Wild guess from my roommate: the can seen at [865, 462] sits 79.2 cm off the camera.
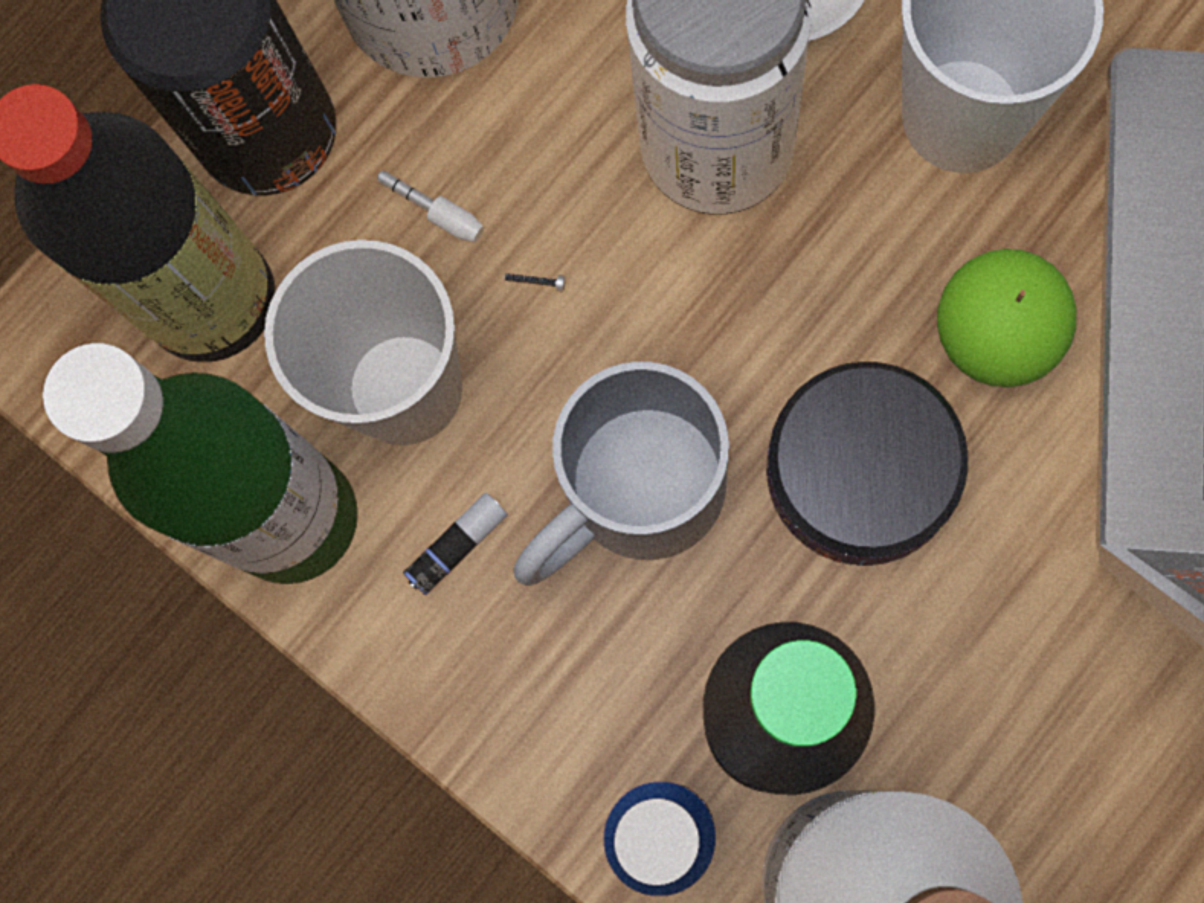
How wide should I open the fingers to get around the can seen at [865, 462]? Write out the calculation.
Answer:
Depth ≈ 68.6 cm
Opposite edges: (766, 463), (968, 463)
Span in pixels = 968 - 766 = 202 px
Focal length ≈ 1630 px
Physical span = depth × span in pixels / focal length = 68.6 × 202 / 1630 = 8.5 cm
